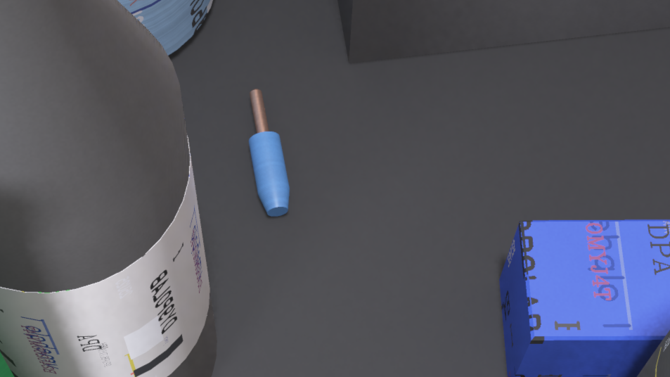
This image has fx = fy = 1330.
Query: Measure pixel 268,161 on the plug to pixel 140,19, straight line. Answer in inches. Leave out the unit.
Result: 2.3
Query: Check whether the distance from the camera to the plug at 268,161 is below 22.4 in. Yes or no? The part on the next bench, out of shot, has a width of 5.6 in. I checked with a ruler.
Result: yes
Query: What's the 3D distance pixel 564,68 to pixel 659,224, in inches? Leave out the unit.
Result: 3.5
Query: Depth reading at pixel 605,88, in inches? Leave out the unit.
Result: 17.2
